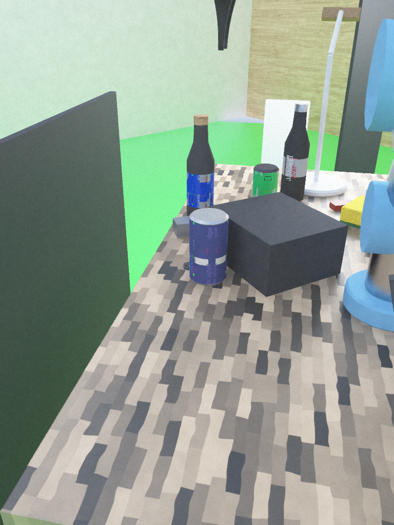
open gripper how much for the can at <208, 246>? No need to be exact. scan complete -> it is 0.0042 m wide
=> Roughly 0.06 m. The 0.0042 m figure must have the wrong number or unit.
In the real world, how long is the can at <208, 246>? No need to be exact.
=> I'd say 0.13 m.
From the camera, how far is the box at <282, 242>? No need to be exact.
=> I'd say 0.75 m.
